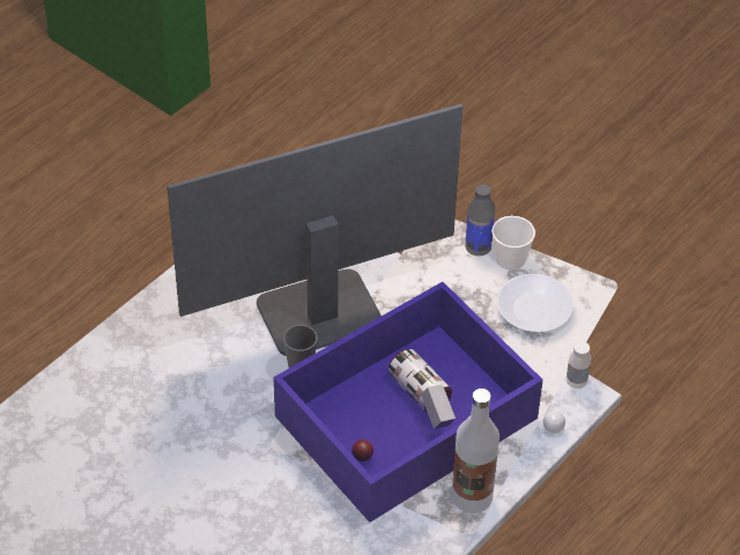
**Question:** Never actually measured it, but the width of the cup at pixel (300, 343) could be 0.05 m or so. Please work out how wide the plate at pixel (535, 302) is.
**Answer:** About 0.15 m.

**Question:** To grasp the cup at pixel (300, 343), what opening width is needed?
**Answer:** About 0.06 m.

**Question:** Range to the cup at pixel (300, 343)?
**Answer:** About 3.65 m.

